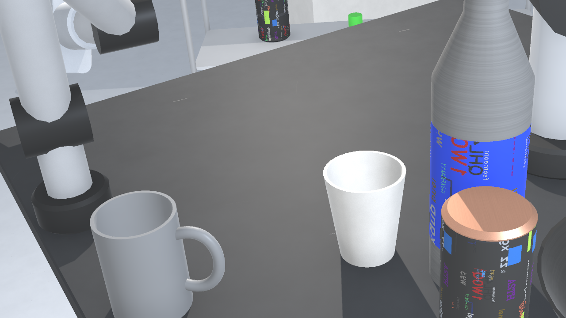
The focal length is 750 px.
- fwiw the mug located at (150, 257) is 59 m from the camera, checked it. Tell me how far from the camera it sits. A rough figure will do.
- It looks closer to 59 centimeters, so I'd double-check that 59 m.
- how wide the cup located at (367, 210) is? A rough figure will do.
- 6 centimeters
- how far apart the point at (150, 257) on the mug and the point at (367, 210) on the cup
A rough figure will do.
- 18 centimeters
